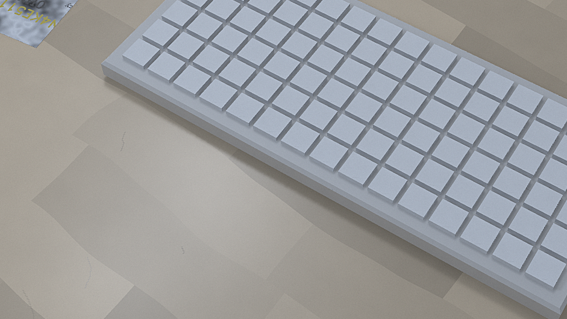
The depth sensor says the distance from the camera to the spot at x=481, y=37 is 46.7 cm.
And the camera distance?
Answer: 46.7 cm.
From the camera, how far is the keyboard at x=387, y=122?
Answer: 42.2 cm.
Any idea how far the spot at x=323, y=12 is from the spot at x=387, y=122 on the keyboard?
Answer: 7.2 cm.
